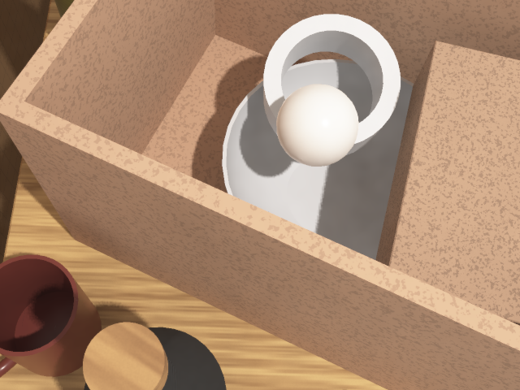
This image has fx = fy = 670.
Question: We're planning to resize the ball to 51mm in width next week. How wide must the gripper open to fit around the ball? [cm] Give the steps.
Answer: Distance: about 44.7 cm
Opposite edges: (288, 96), (346, 153)
Span in pixels = sqrt((346 - 288)^2 + (153 - 96)^2) = 81 px
True span = distance * span in pixels / focal length = 44.7 * 81 / 670 = 5.4 cm
